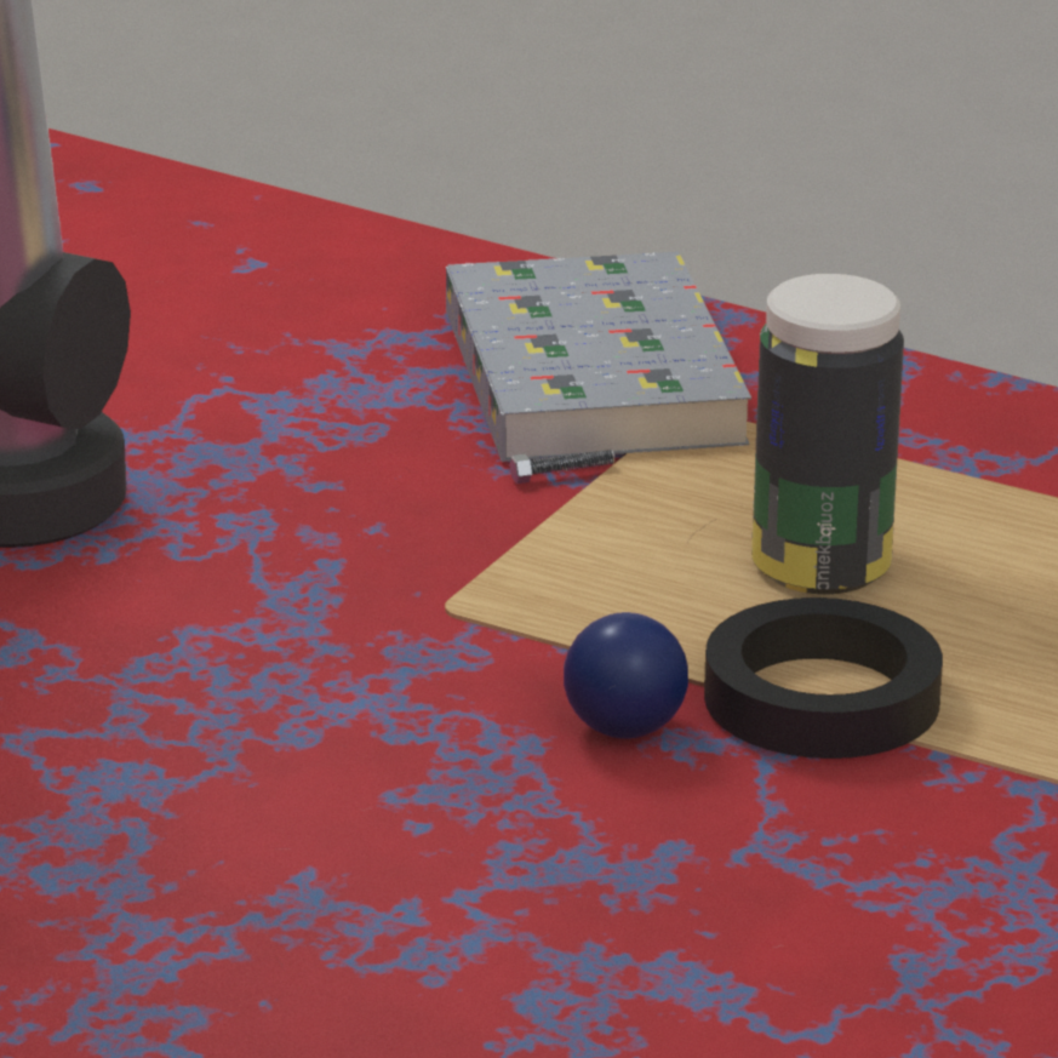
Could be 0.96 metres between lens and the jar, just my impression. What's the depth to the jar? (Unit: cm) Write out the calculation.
True span ≈ 6.7 cm
Opposite edges: (757, 431), (899, 436)
Span in the image = √((899 - 757)² + (436 - 431)²) = 142 px
Focal length ≈ 4250 px
Depth = focal length · true span / span in the image = 4250 · 6.7 / 142 = 200.5 cm
